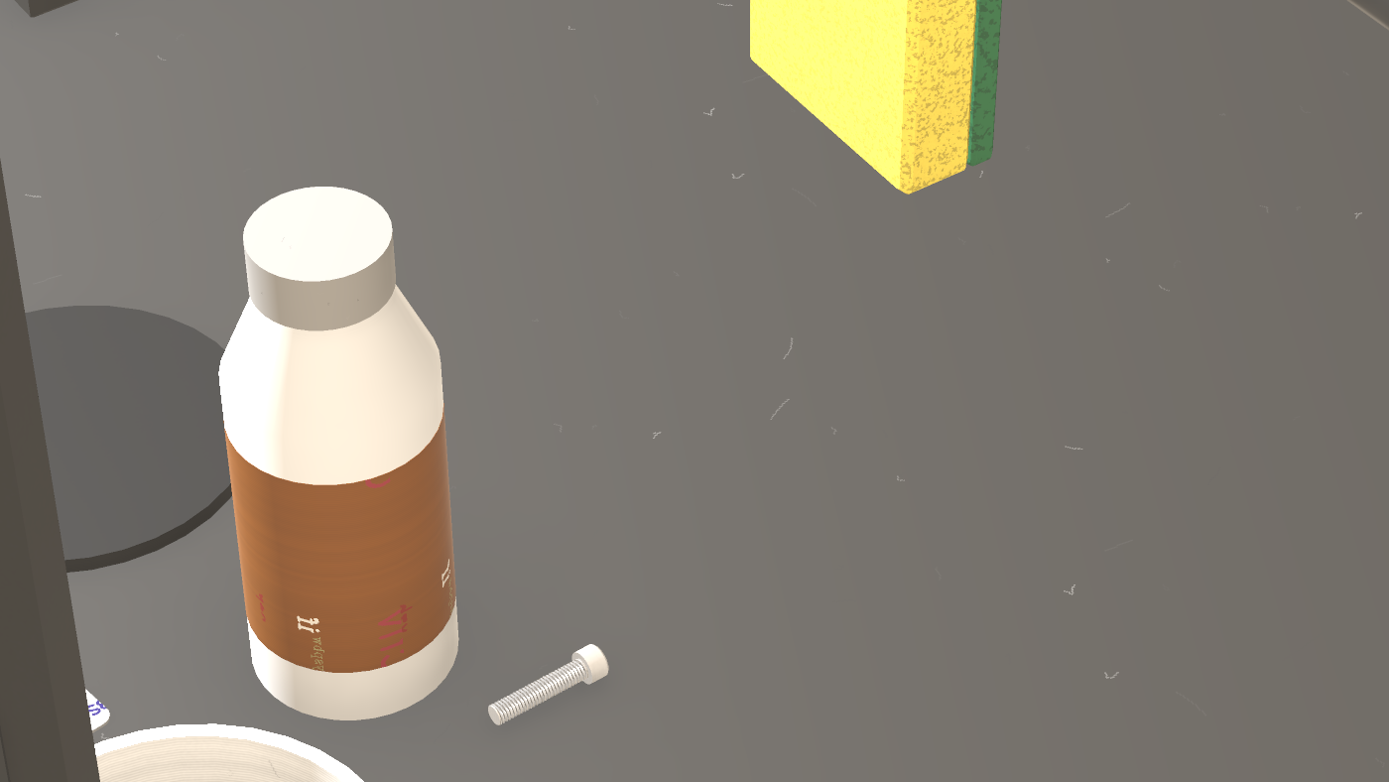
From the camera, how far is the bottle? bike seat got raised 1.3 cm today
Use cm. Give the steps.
Actual span: about 4.5 cm
Edges: (229, 464), (446, 441)
Span in the image = sqrt((446 - 229)^2 + (464 - 441)^2) = 218 px
Focal length: about 3800 px
Distance = focal length * actual span / span in the image = 3800 * 4.5 / 218 = 78.4 cm
